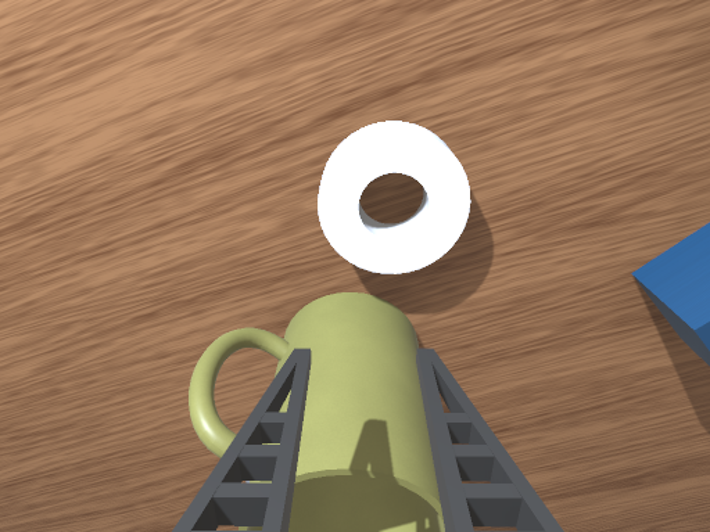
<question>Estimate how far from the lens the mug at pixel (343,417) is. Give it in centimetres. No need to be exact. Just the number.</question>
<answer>17</answer>
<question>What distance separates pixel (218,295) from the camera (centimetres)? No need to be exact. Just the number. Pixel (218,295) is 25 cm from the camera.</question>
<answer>25</answer>
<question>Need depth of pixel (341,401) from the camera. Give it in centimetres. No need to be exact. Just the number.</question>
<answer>18</answer>
